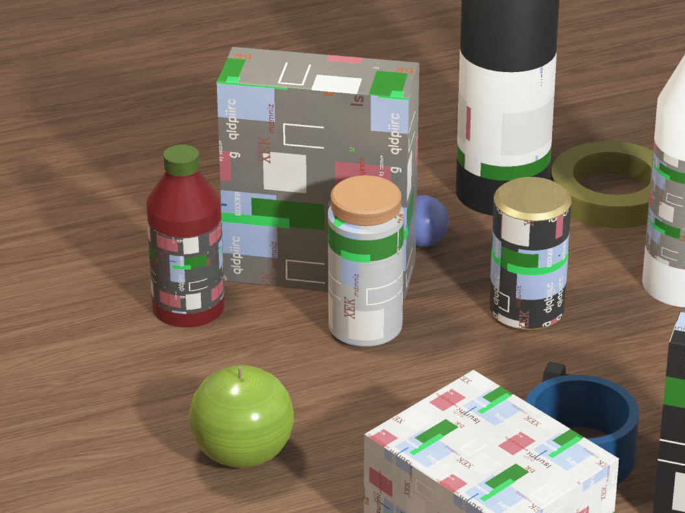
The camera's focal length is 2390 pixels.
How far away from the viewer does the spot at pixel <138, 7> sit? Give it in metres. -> 2.57 m.
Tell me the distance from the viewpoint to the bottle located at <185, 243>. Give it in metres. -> Roughly 2.04 m from the viewpoint.
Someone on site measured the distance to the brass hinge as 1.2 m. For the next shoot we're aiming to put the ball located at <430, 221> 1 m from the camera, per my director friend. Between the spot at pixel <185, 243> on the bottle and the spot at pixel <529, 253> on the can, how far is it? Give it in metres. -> About 0.29 m apart.
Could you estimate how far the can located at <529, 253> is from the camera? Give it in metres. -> Around 2.03 m.
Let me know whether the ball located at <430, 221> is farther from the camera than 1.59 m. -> yes
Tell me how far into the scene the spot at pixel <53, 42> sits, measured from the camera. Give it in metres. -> It's 2.51 m away.
